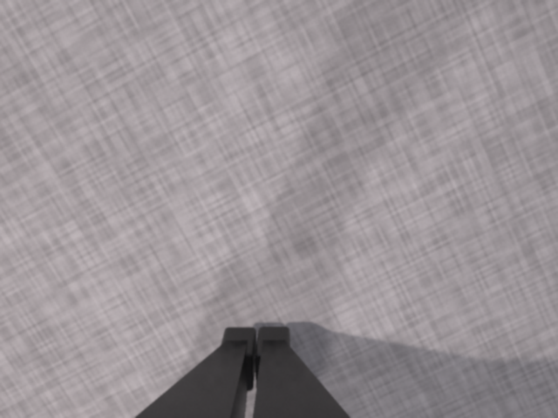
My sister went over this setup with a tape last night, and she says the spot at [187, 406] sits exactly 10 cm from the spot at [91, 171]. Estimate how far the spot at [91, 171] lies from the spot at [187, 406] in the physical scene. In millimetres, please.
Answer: Based on your figure, 100 mm.
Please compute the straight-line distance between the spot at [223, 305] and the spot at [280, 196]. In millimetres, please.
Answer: Straight line: 47 mm.
